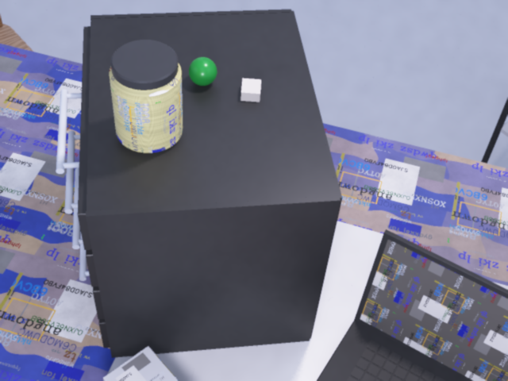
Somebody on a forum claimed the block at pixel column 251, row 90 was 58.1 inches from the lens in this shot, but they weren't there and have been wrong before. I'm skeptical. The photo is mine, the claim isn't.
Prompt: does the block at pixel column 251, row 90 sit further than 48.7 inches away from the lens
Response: No

